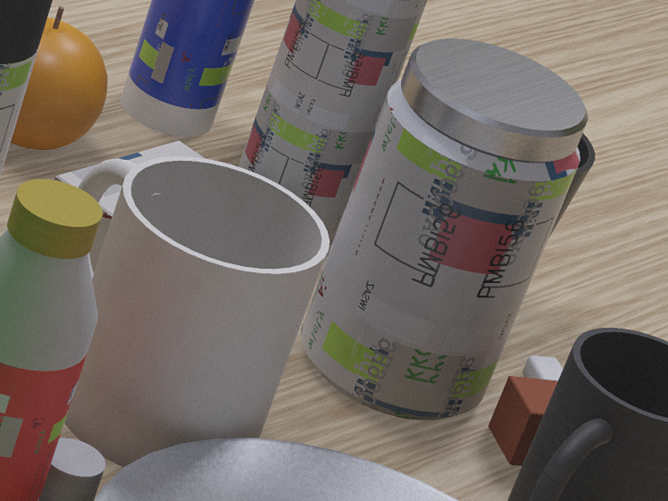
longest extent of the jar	0.155 m
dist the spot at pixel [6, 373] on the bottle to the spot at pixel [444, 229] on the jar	0.226 m
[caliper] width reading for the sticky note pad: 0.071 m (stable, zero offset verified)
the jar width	0.08 m
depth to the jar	1.166 m
